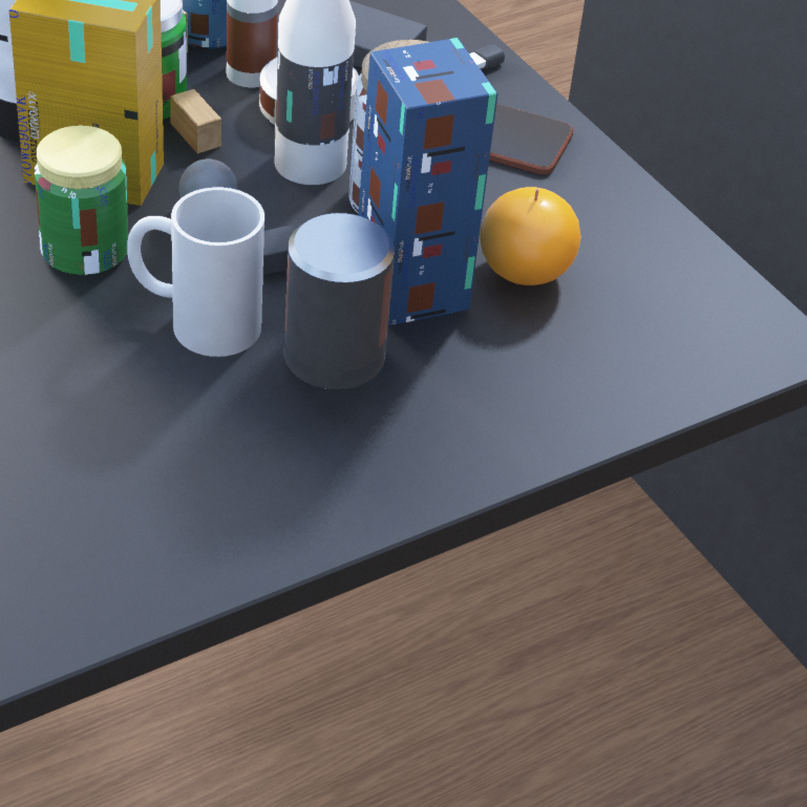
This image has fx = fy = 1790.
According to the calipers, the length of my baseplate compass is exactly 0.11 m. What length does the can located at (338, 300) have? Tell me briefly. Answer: 0.13 m.
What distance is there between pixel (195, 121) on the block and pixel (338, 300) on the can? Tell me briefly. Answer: approx 0.31 m
